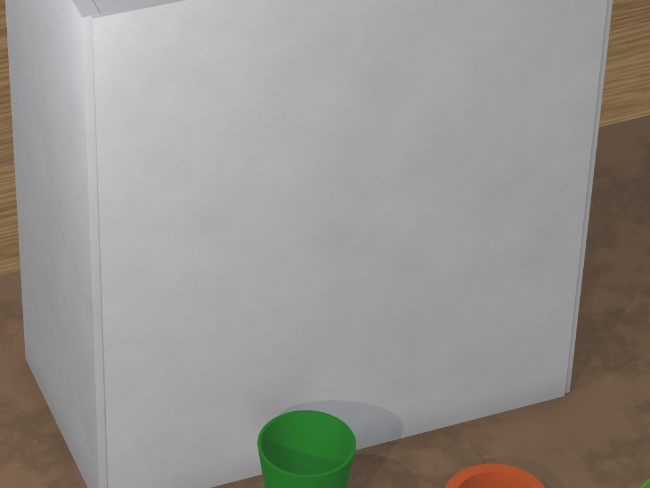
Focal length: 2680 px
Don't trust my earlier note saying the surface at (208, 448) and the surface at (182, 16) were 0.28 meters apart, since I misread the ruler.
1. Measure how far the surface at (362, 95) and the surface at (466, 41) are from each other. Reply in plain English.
It's about 0.1 meters.
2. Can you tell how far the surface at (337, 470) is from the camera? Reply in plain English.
2.37 meters or so.
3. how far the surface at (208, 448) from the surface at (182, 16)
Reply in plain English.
roughly 0.48 meters
